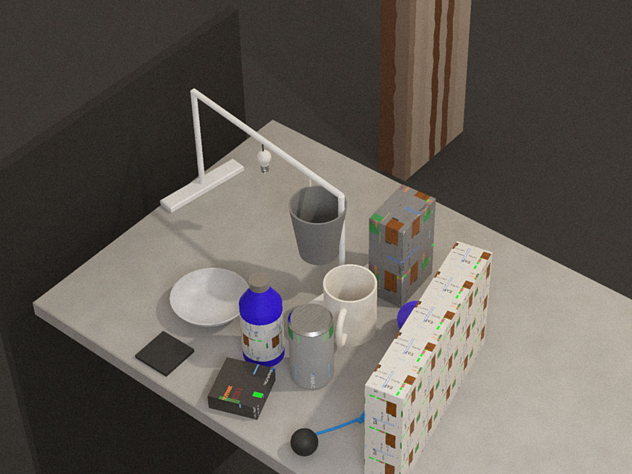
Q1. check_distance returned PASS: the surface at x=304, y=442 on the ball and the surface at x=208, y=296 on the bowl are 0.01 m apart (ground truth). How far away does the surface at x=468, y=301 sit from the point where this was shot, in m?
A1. 2.01 m

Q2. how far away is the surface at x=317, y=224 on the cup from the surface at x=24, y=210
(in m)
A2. 0.49 m

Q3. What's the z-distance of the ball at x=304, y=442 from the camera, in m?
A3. 2 m

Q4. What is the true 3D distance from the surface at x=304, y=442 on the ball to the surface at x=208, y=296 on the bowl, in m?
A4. Roughly 0.36 m. The 0.01 m figure must have the wrong number or unit.

